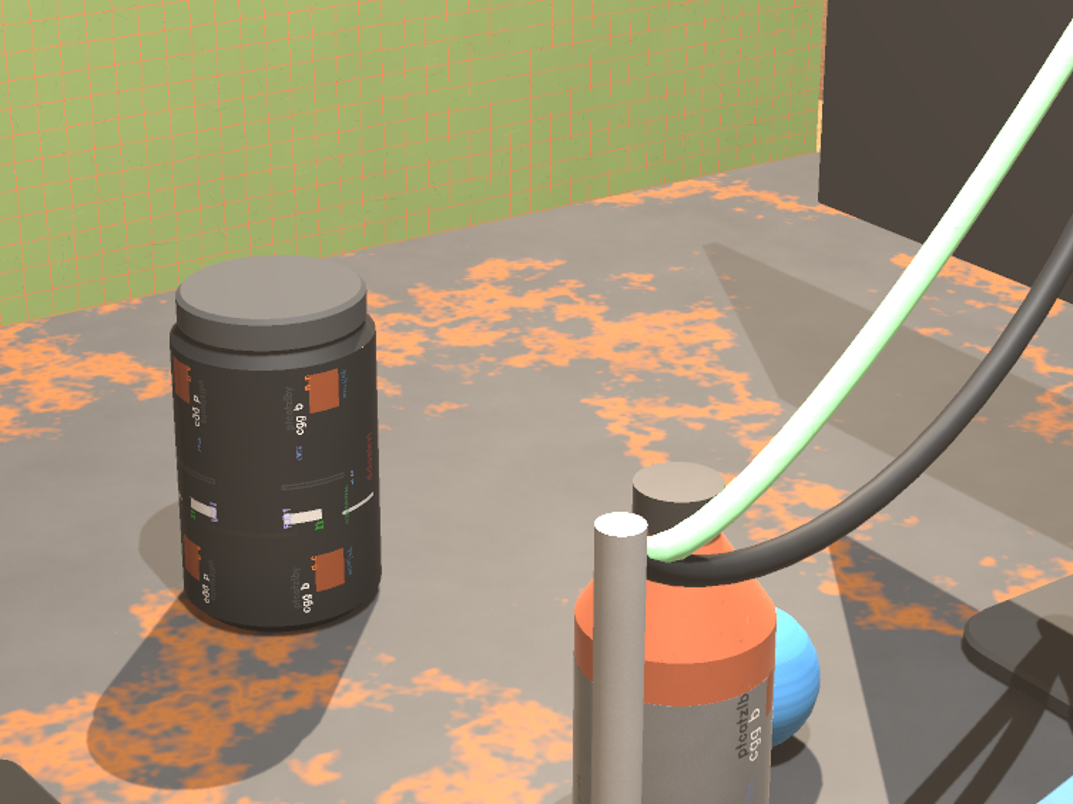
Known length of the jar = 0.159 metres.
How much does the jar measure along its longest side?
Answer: 0.159 metres
